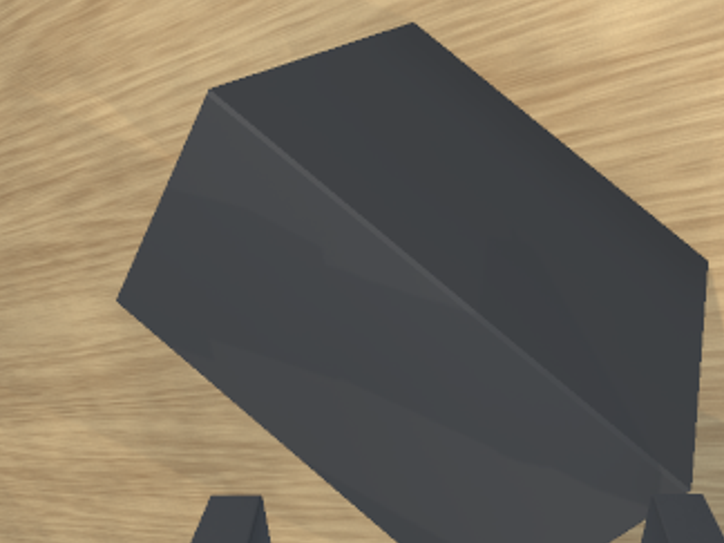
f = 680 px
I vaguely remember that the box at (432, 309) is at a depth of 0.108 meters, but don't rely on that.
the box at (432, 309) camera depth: 0.128 meters
